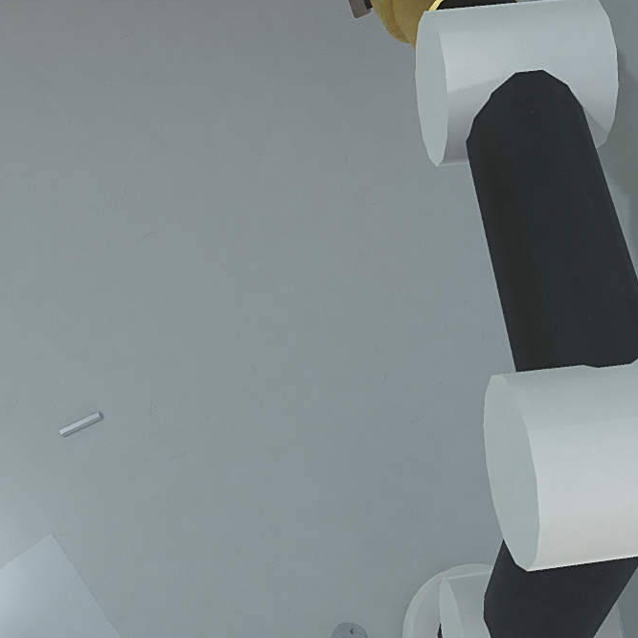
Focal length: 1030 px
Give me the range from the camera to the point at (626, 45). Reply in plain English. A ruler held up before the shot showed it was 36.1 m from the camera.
Roughly 36.1in. The 36.1 m figure must have the wrong number or unit.

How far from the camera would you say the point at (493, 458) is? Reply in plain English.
I'd estimate 18.3in.

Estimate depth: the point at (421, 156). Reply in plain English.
36.7in.

